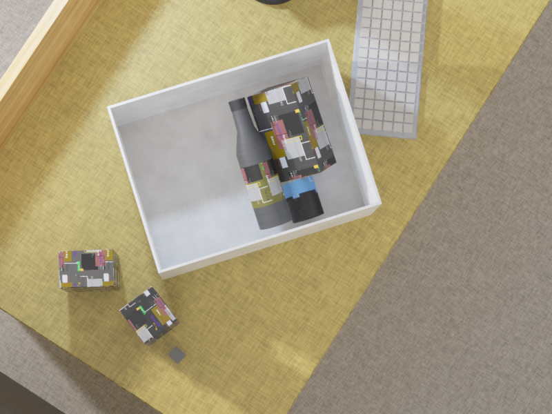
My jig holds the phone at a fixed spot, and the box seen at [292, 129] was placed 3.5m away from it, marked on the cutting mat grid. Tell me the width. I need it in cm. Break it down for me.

Depth = 350.0 cm (given)
Edge pixels: (265, 140), (321, 120)
Span in the image = sqrt((321 - 265)**2 + (140 - 120)**2) = 59 px
Focal length ~ 1680 px
True span = depth * span in the image / focal length = 350.0 * 59 / 1680 = 12.3 cm
